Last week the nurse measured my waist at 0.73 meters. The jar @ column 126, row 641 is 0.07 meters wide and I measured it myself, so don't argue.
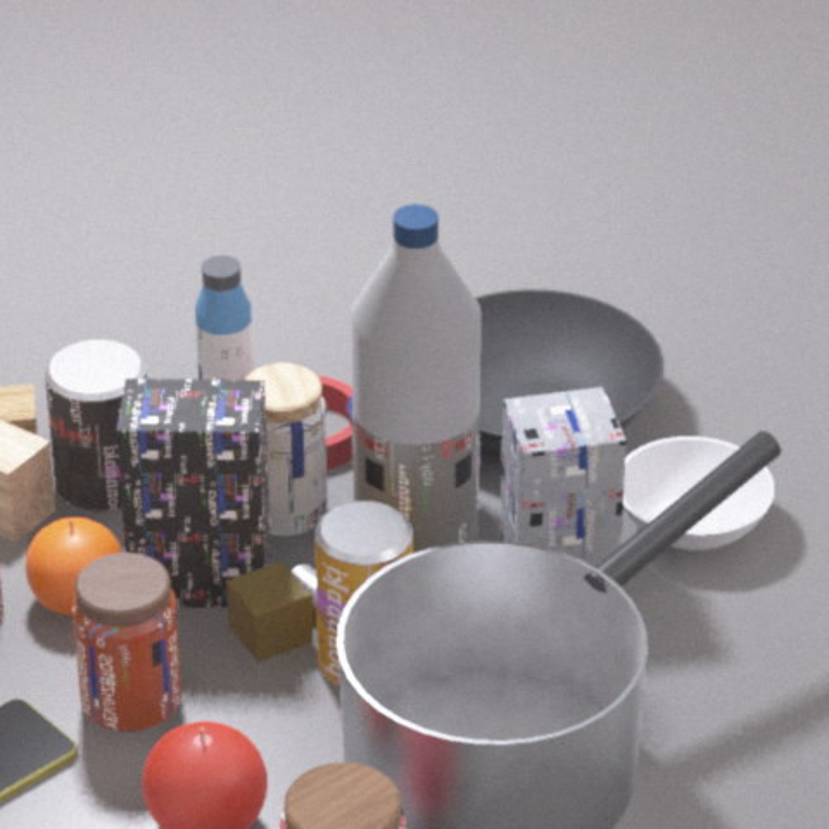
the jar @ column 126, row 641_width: 0.07 meters
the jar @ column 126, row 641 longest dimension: 0.13 meters
